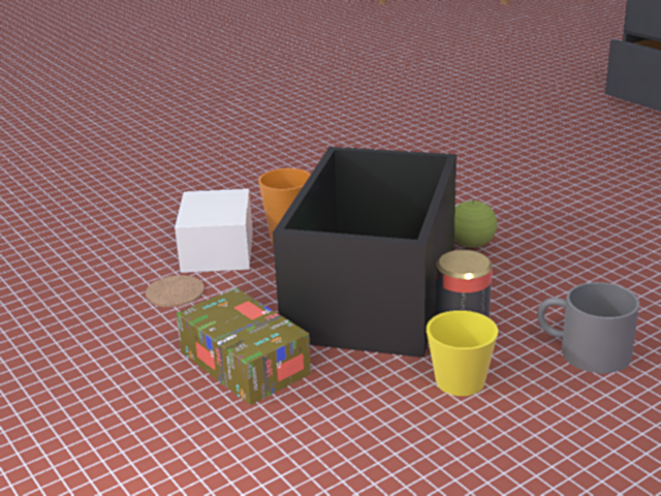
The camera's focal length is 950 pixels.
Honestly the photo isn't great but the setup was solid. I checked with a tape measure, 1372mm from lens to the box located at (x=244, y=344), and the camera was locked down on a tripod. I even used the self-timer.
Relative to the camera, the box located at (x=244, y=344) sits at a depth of 1372mm.
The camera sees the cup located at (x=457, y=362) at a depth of 1328mm.
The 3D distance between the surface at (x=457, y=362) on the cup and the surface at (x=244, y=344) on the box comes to 306mm.
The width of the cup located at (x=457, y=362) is 84mm.
